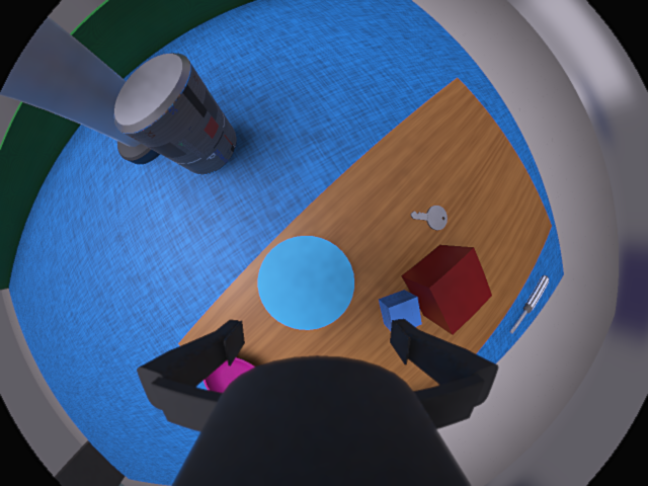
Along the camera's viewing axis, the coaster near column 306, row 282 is 213 millimeters out.
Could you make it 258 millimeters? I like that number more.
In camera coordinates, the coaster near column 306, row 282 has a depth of 213 millimeters.
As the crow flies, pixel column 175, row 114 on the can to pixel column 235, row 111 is 127 millimeters.
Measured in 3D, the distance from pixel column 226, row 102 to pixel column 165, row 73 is 132 millimeters.
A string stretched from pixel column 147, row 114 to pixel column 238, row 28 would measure 263 millimeters.
